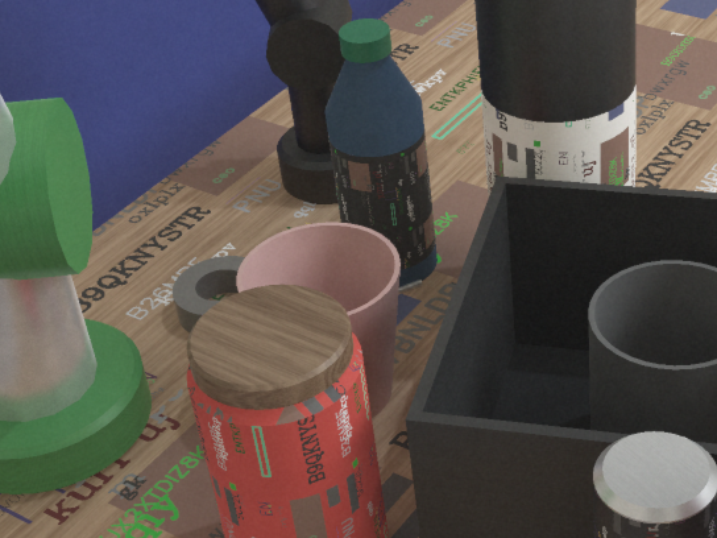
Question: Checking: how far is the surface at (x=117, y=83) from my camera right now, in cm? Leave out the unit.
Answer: 122.4

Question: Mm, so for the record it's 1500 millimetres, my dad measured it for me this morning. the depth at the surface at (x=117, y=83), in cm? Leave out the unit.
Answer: 150

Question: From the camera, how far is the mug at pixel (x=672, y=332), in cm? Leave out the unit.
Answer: 98.4

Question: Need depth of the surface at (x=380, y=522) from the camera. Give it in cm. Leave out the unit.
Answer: 91.3

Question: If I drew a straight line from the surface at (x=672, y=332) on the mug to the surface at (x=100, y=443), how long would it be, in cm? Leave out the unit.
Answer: 39.6

